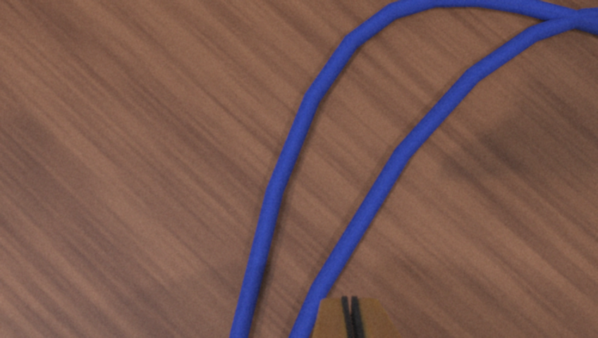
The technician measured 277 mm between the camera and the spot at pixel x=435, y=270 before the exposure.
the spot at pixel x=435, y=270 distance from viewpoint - 277 mm
